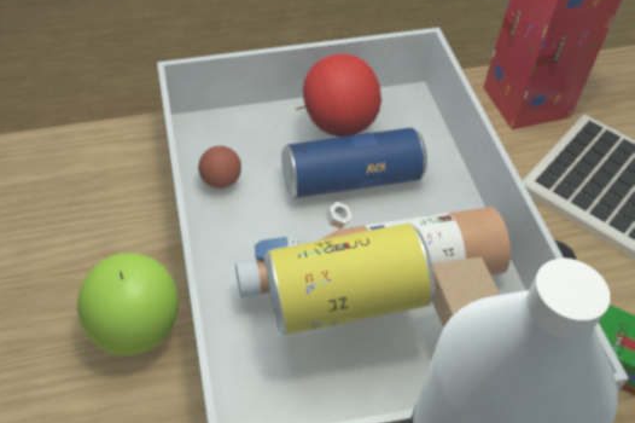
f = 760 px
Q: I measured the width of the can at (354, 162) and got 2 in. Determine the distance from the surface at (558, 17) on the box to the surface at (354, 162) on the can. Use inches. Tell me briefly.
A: It comes to 9.1 in.
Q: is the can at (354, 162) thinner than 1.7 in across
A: No.
